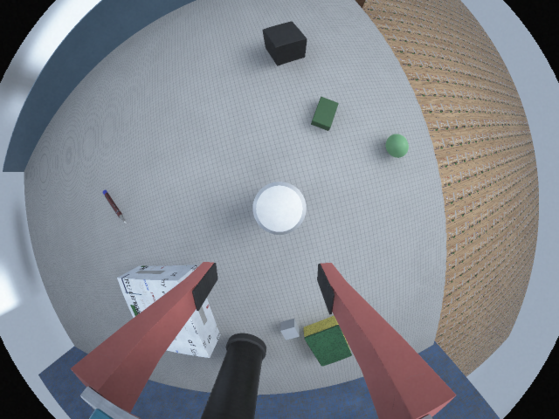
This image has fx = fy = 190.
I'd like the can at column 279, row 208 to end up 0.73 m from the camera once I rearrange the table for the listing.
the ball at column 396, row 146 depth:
0.262 m.
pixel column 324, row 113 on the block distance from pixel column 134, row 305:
0.508 m.
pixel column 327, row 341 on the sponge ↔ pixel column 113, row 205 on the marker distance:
0.544 m.
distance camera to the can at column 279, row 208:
0.183 m.
